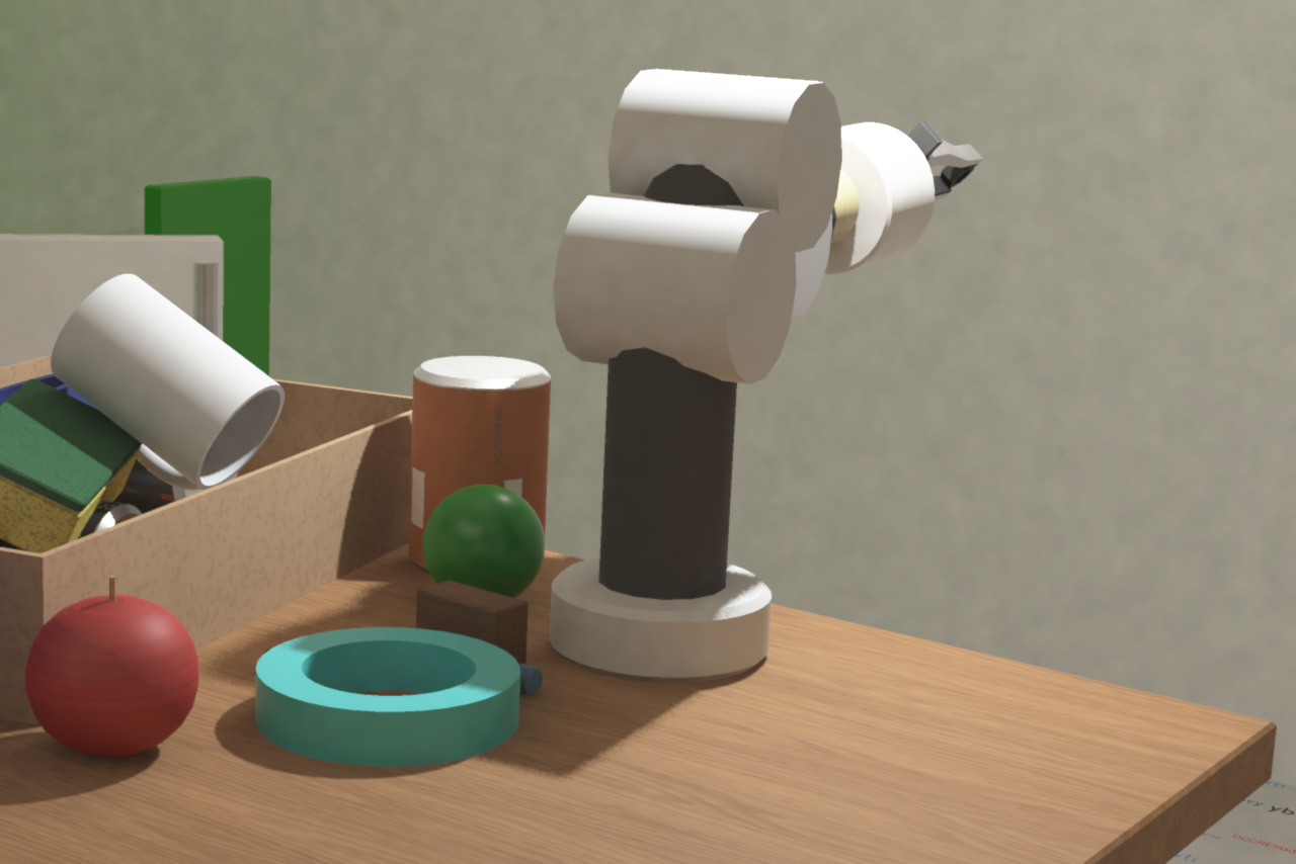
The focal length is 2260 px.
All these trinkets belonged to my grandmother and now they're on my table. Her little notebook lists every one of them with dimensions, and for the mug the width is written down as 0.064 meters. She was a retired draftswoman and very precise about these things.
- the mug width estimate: 0.064 meters
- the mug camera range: 1.114 meters
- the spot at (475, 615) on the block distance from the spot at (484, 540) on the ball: 0.082 meters
